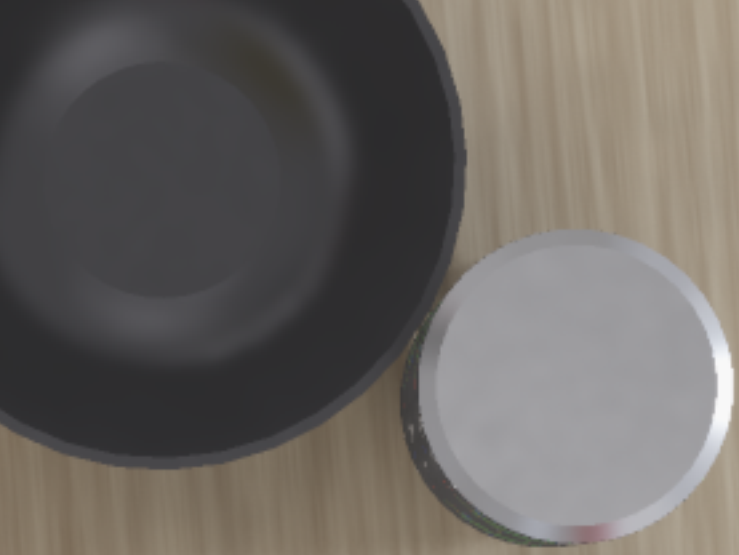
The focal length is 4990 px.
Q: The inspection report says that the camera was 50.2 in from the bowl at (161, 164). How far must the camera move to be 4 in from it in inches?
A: 46.2 in
